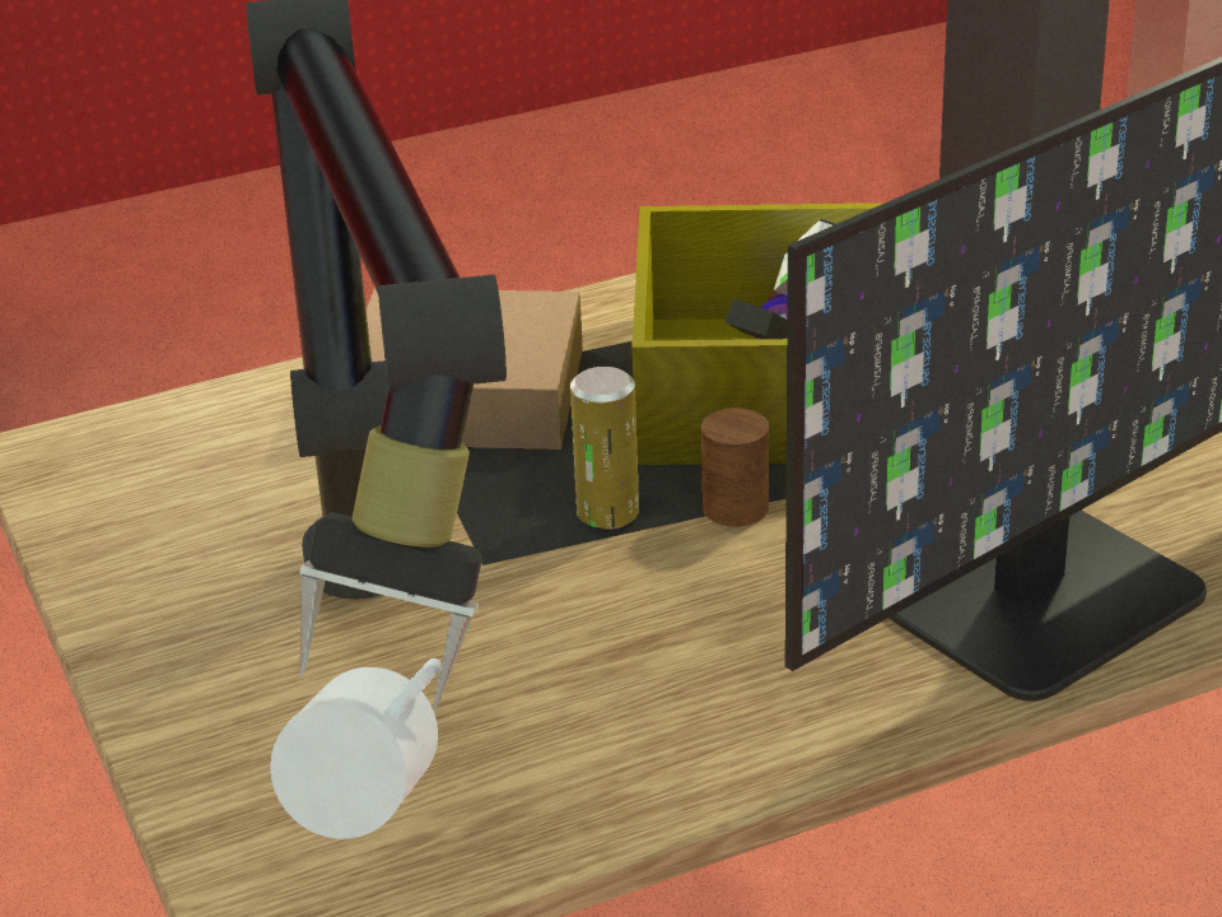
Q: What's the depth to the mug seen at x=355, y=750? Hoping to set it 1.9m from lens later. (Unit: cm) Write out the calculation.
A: True span ≈ 12.5 cm
Opposite edges: (299, 823), (407, 678)
Apparent span = √((407 - 299)² + (823 - 678)²) = 181 px
Focal length ≈ 2360 px
Distance from the camera = focal length · true span / apparent span = 2360 · 12.5 / 181 = 163.0 cm
